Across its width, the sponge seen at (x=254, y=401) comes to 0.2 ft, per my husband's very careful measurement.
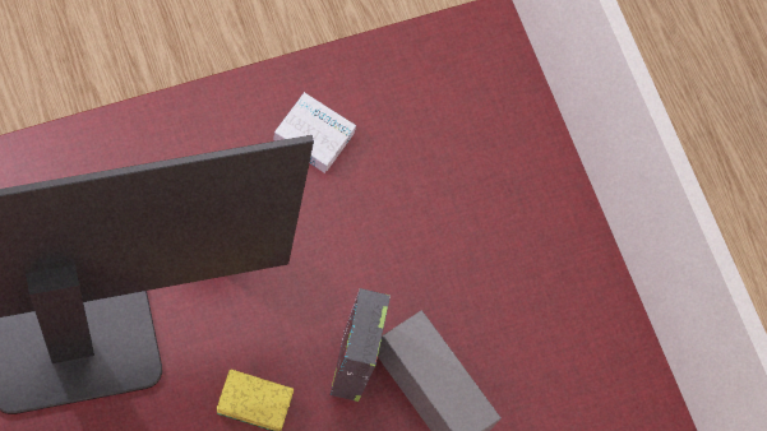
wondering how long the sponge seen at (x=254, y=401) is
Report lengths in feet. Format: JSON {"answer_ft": 0.3}
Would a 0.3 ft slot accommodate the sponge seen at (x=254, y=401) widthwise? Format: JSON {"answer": true}
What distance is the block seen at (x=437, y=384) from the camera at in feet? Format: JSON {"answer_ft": 6}
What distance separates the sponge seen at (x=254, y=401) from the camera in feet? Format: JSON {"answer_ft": 6.1}
